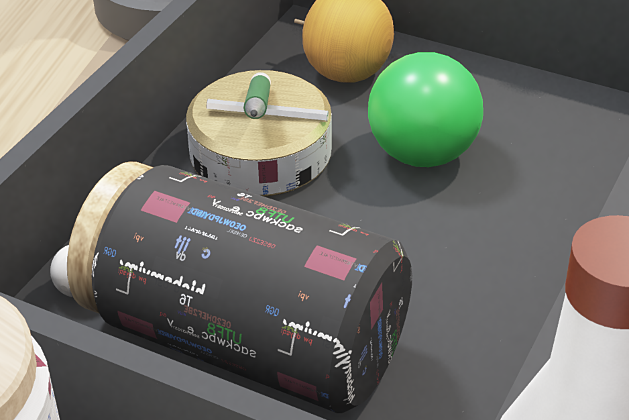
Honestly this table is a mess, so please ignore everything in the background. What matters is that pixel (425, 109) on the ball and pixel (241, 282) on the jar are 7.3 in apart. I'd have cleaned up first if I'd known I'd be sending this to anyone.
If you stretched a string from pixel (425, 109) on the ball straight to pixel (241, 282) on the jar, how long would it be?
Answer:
The straight-line distance between pixel (425, 109) on the ball and pixel (241, 282) on the jar is 7.3 in.
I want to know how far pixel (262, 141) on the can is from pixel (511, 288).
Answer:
Taking depth into account, pixel (262, 141) on the can and pixel (511, 288) are 6.4 in apart.
